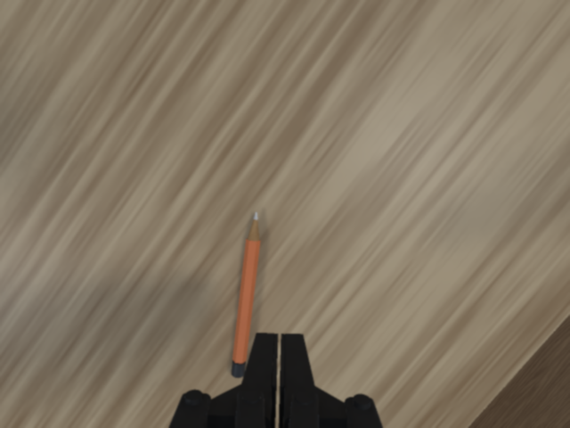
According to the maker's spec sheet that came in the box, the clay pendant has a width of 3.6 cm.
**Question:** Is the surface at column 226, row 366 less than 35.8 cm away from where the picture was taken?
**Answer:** yep

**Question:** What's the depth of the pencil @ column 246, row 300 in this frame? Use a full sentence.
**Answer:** The depth of the pencil @ column 246, row 300 is 23.1 cm.

